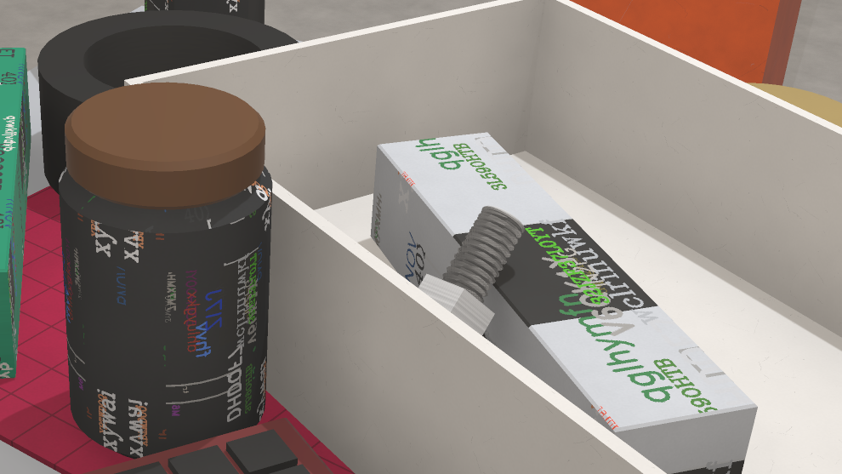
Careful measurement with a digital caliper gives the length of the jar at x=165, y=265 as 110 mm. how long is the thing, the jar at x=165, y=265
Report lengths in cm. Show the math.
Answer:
True size = 11.0 cm (given)
So the length is 11.0 cm.
